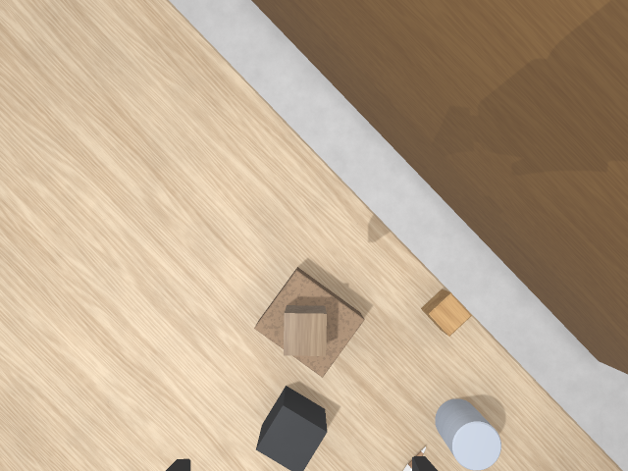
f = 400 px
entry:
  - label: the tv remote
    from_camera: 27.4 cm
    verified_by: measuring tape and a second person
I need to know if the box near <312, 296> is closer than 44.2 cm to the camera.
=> Yes
